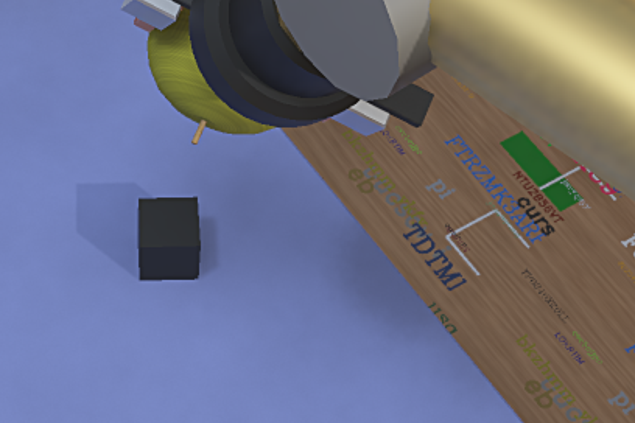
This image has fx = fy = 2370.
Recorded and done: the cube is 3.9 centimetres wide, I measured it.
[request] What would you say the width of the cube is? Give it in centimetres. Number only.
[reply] 3.9
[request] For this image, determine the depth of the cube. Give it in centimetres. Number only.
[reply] 148.6
